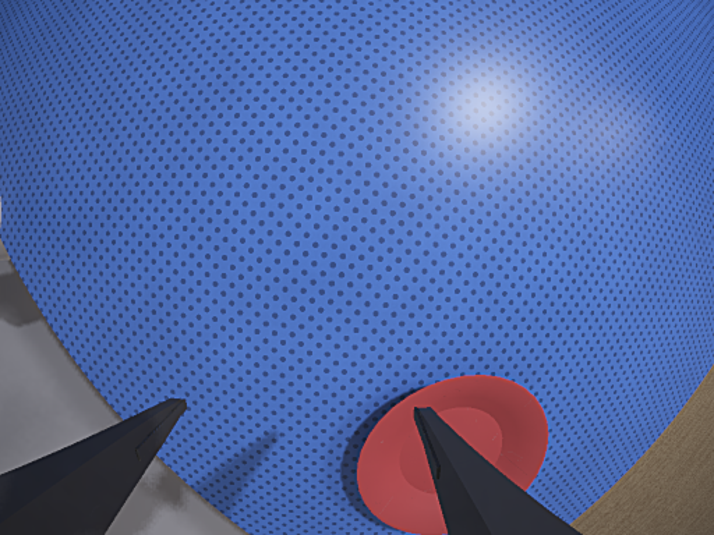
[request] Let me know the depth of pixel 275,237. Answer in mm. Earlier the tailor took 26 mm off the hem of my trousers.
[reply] That's 236 mm.
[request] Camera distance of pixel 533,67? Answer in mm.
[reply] 233 mm from the camera.
